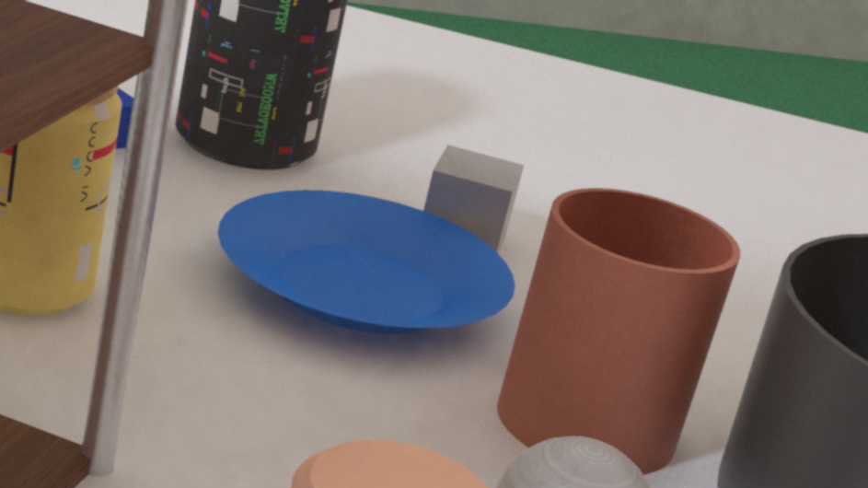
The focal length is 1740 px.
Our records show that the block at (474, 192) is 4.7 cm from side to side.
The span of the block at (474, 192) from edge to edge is 4.7 cm.
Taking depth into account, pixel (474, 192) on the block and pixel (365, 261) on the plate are 7.5 cm apart.
